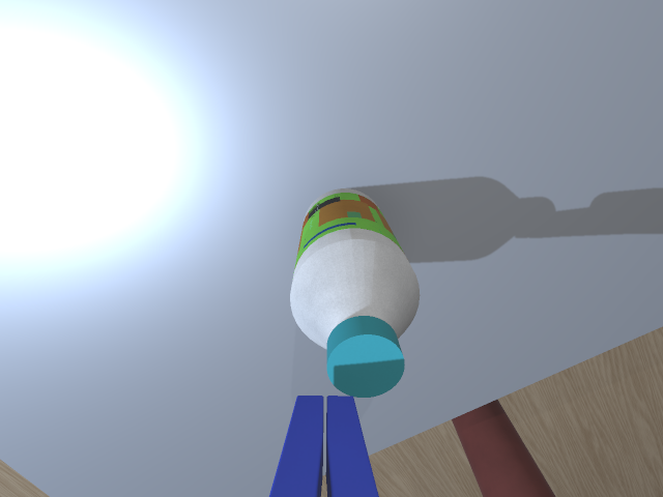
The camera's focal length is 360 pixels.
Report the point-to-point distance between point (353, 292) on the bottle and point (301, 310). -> Close to 3.3 cm.
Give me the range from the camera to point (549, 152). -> Its depth is about 27.8 cm.
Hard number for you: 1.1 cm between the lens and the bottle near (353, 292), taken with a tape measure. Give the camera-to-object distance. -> I think there's been a mix-up: it looks like 15.6 cm, not 1.1 cm.
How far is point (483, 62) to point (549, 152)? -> 8.8 cm or so.
